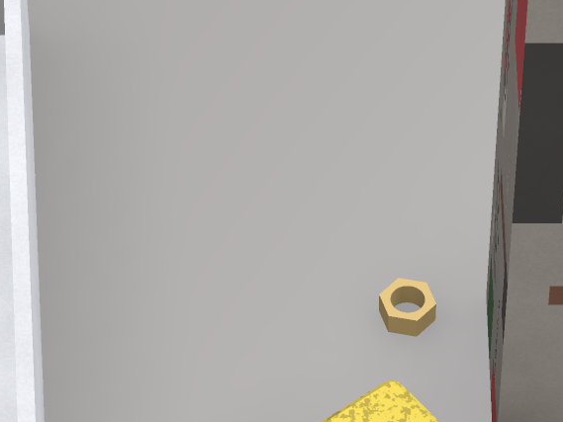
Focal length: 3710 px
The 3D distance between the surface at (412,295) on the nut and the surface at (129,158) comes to 4 in.
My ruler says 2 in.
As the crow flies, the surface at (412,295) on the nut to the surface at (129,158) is 2 in.
